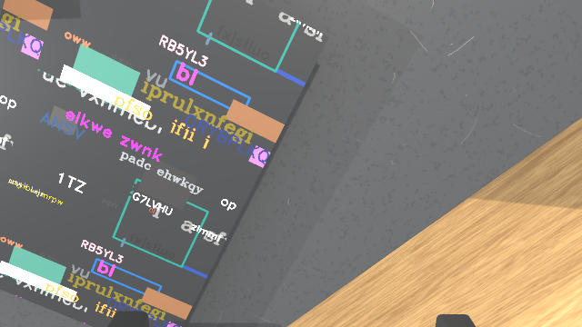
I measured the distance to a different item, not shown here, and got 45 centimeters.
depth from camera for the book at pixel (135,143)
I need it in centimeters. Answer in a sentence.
Its depth is about 22.3 centimeters.
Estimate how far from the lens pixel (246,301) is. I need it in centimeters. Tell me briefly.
About 27.8 centimeters.
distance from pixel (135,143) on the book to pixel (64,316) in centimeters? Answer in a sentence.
It comes to 15.9 centimeters.
